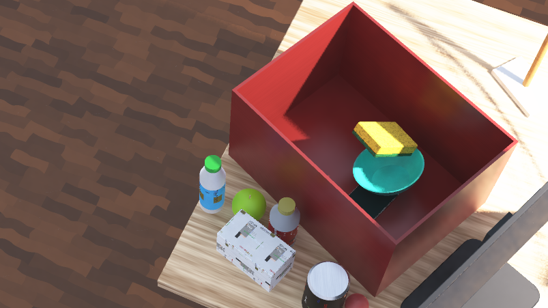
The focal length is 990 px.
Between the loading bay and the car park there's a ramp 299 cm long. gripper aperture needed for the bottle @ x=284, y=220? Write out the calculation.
Distance from the camera ~ 176.9 cm
Opposite edges: (269, 218), (298, 223)
Apparent size = sqrt((298 - 269)**2 + (223 - 218)**2) = 29 px
Real size = distance from the camera * apparent size / focal length = 176.9 * 29 / 990 = 5.2 cm
